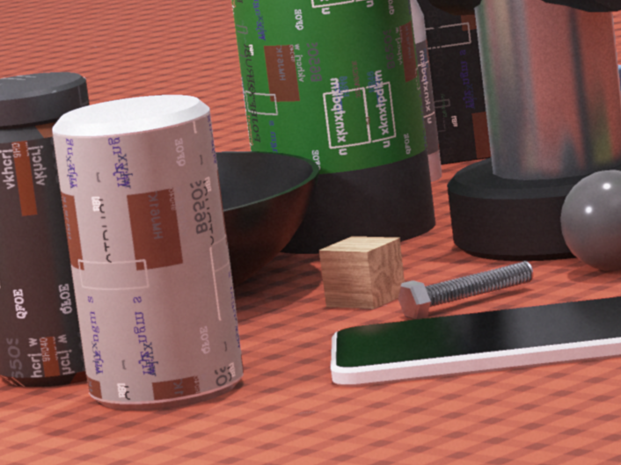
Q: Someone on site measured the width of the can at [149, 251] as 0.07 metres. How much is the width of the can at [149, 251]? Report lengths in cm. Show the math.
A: Physical size ≈ 7.0 cm (from the question)
Answer: 7.0 cm
